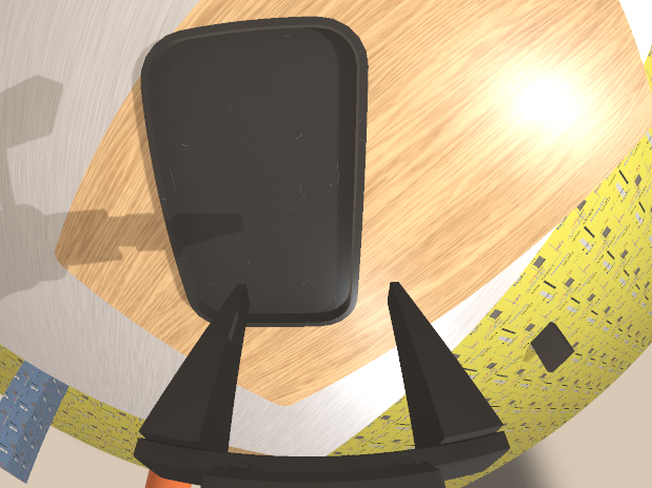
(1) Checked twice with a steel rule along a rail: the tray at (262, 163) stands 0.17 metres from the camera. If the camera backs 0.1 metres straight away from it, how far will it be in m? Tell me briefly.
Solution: It works out to 0.27 metres.
